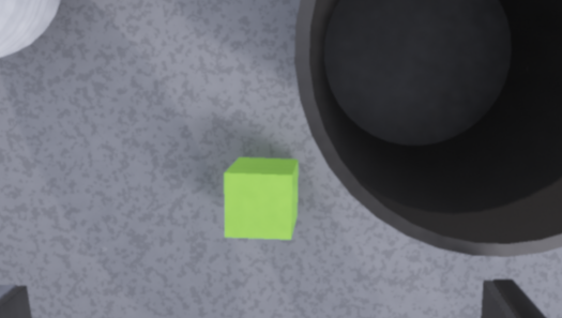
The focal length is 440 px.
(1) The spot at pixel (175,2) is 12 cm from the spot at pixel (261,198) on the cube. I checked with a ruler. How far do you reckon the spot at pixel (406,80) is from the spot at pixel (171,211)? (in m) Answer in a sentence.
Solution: The direct distance between the spot at pixel (406,80) and the spot at pixel (171,211) works out to 0.16 meters.
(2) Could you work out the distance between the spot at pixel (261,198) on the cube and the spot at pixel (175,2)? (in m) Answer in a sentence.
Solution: Measured in 3D, the distance from the spot at pixel (261,198) on the cube to the spot at pixel (175,2) is 0.12 meters.
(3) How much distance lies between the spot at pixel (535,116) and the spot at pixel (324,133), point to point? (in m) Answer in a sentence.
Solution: Measured point to point, the spot at pixel (535,116) and the spot at pixel (324,133) are 0.123 meters apart.
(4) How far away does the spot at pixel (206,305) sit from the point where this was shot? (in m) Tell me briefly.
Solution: The depth of the spot at pixel (206,305) is 0.293 meters.
